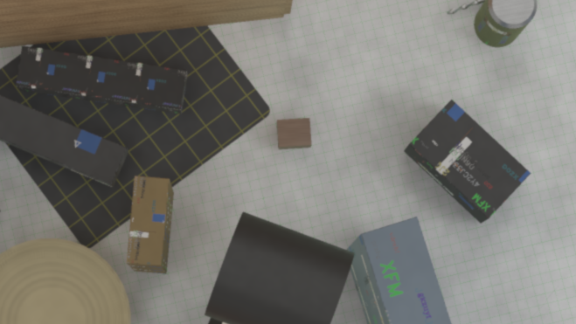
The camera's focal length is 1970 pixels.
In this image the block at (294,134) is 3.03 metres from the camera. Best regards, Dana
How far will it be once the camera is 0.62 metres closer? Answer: That would be 2.41 metres.
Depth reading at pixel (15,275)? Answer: That's 3.01 metres.
